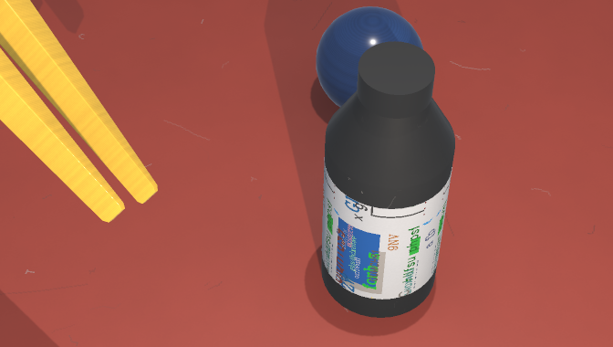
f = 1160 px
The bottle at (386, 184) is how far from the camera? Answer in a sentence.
Seen from the camera, the bottle at (386, 184) lies at a depth of 46.3 centimeters.
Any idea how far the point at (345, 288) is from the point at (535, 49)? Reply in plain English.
Straight-line distance, the point at (345, 288) to the point at (535, 49): 20.8 centimeters.
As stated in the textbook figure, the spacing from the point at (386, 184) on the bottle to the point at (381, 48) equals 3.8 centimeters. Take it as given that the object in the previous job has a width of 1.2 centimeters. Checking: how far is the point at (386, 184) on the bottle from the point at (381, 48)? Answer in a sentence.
Measured point to point, the point at (386, 184) on the bottle and the point at (381, 48) are 3.8 centimeters apart.
